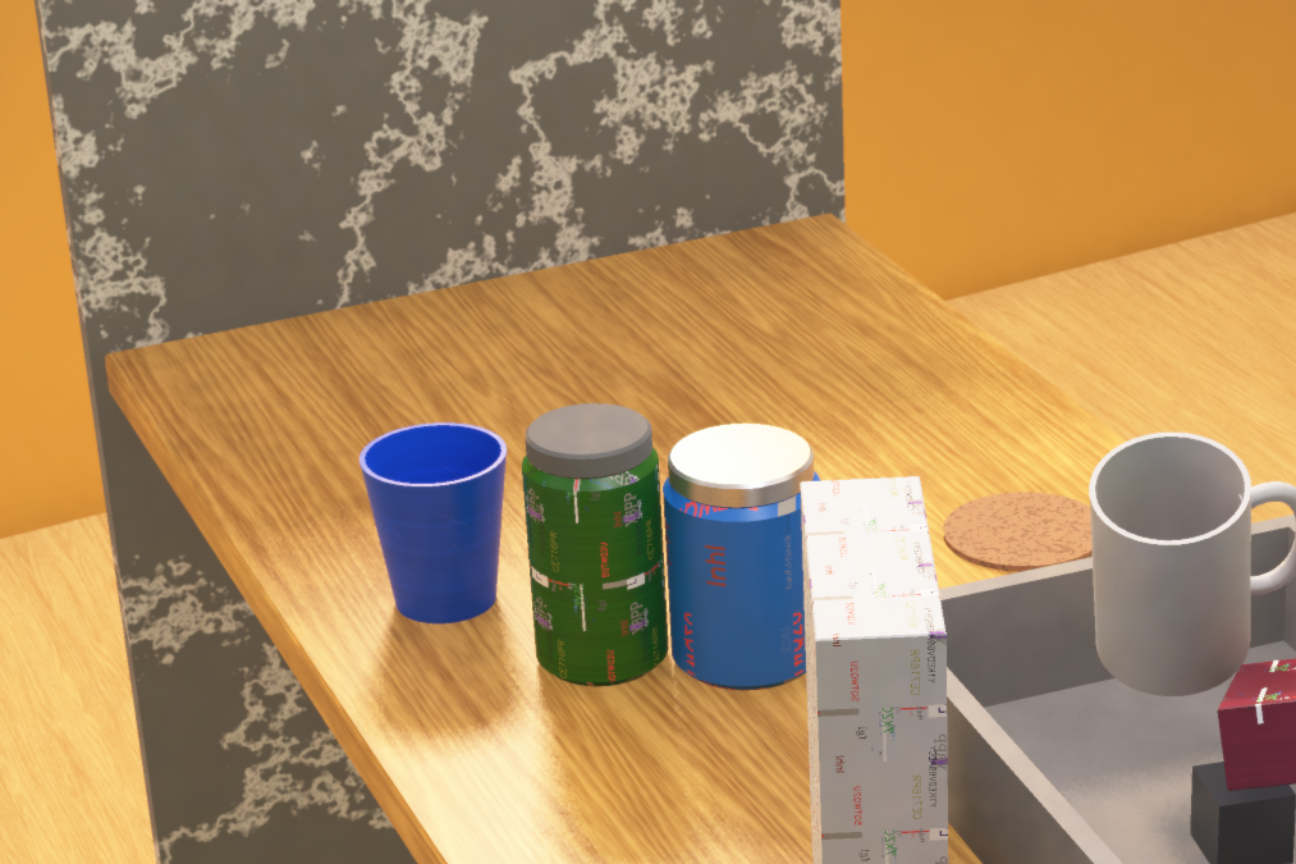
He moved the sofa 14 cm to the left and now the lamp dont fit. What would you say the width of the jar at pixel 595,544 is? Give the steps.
Distance from the camera ≈ 181.2 cm
Edge pixels: (528, 549), (662, 540)
Size in pixels = √((662 - 528)² + (549 - 540)²) = 134 px
Focal length ≈ 3290 px
Real size = distance from the camera · size in pixels / focal length = 181.2 · 134 / 3290 = 7.4 cm
